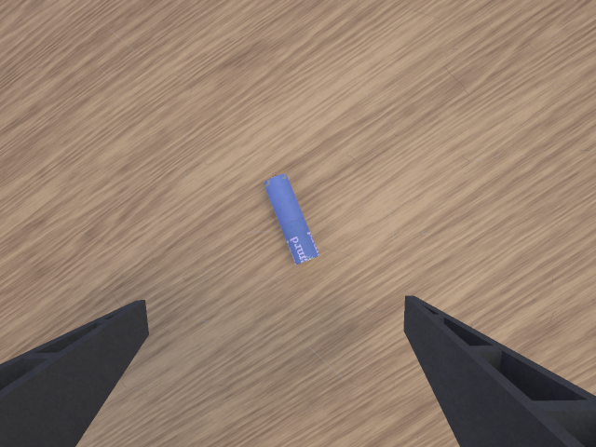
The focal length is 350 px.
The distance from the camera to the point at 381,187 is 7.9in.
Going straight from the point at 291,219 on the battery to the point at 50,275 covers 6.3in.
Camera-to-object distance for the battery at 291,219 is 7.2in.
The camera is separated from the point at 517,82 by 7.4in.
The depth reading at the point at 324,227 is 7.6in.
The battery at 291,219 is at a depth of 7.2in.
